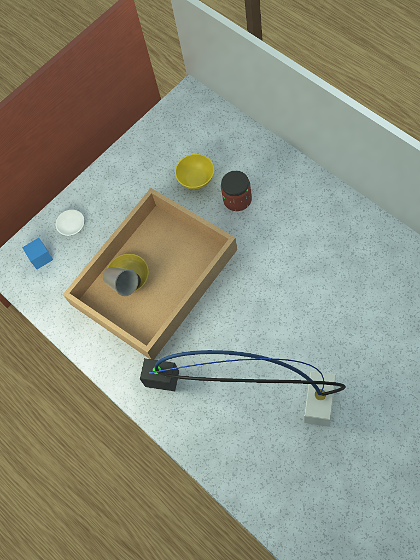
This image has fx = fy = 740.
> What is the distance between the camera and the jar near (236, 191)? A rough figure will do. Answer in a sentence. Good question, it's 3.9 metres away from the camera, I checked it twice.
It's 3.9 metres away.
